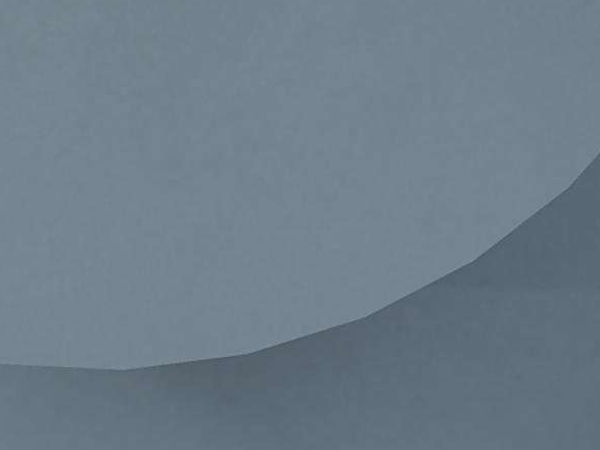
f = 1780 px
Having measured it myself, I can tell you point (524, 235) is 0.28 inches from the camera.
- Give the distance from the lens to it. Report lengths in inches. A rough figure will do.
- Roughly 12 inches. The 0.28 inches figure must have the wrong number or unit.
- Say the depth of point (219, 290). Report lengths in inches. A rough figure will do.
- 7 inches.
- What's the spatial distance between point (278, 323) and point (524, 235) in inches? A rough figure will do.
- 5 inches.
